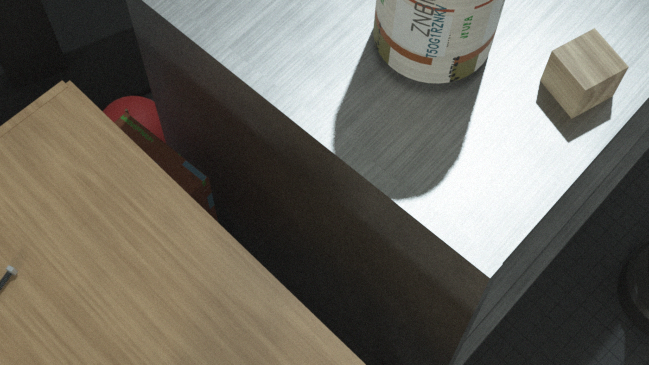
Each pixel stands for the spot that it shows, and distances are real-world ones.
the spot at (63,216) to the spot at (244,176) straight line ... 178 mm
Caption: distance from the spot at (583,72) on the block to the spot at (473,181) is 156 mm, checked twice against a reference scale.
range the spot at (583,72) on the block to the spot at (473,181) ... 156 mm
